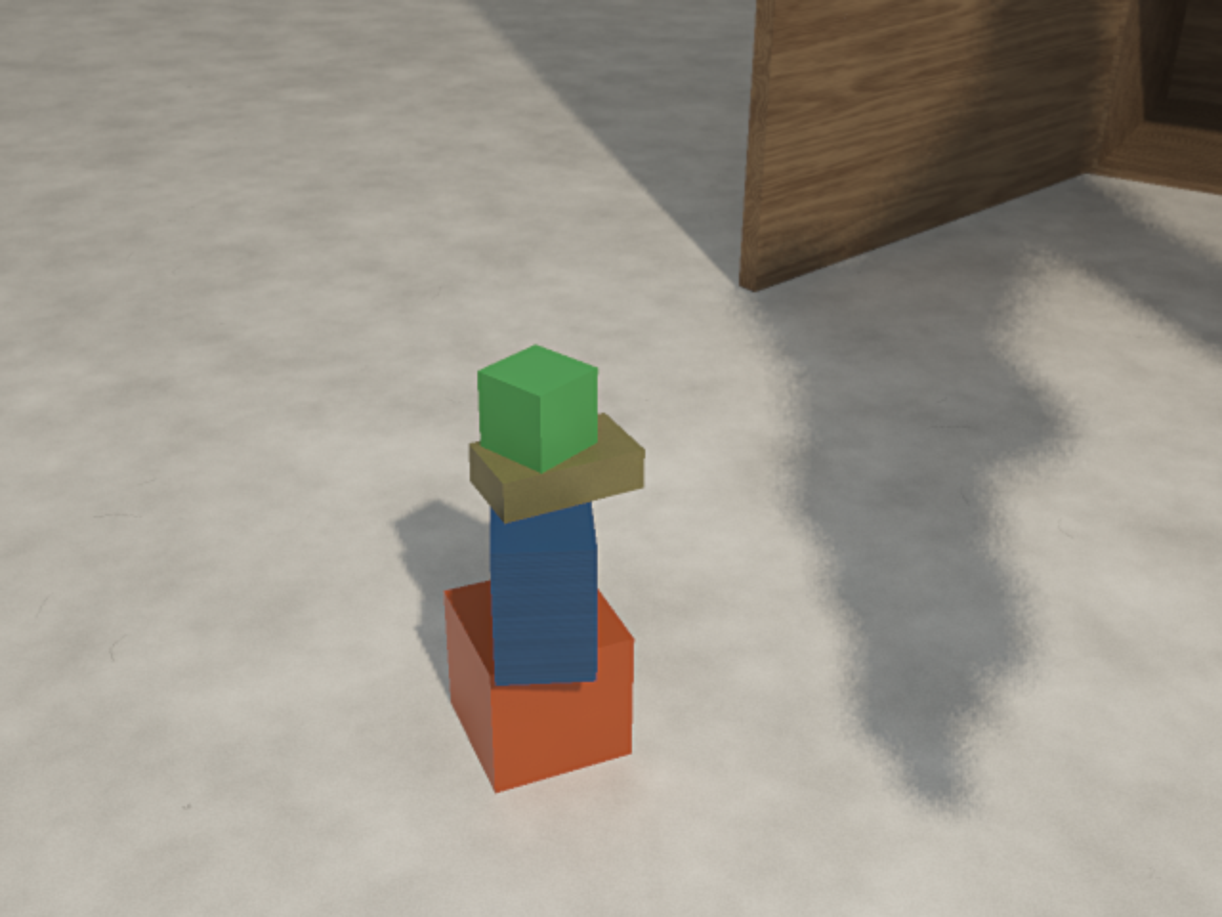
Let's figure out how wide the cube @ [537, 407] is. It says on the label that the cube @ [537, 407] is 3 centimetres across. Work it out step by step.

Real span ≈ 3.0 cm, as given
No estimate is needed, so the answer is 3.0 cm.
